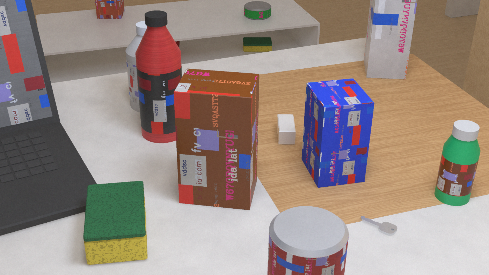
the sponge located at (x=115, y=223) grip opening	2.6 inches
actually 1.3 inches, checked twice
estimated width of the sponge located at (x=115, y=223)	1.3 inches
